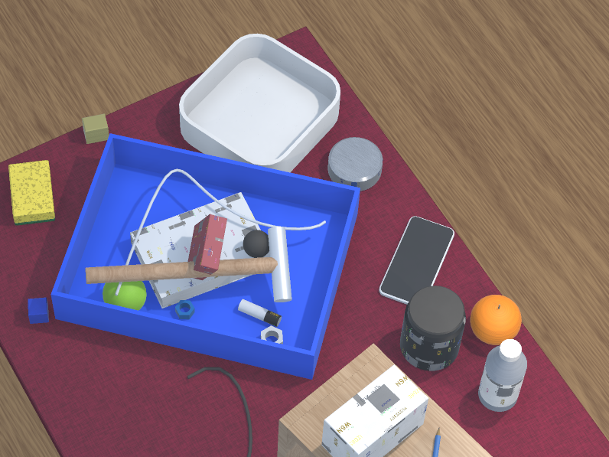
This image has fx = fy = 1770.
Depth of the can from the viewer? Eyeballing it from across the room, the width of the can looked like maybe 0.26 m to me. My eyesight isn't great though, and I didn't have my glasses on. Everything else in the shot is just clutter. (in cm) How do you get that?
Physical size ~ 8.4 cm
Endpoints: (330, 154), (381, 170)
Apparent size = sqrt((381 - 330)**2 + (170 - 154)**2) = 53 px
Distance from the camera = focal length * physical size / apparent size = 1770 * 8.4 / 53 = 280.5 cm
